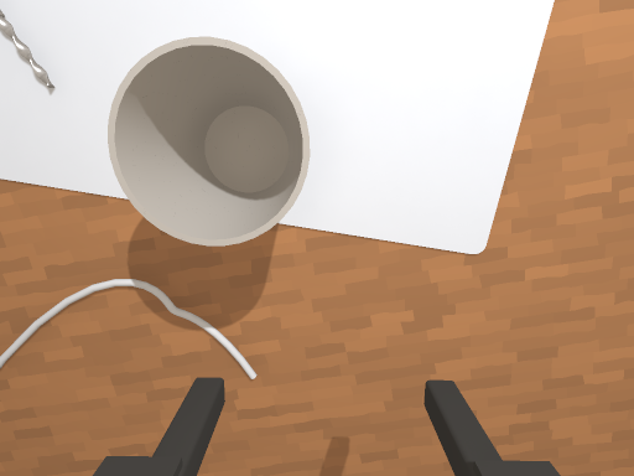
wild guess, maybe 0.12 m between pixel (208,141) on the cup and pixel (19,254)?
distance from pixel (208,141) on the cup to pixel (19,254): 0.162 m
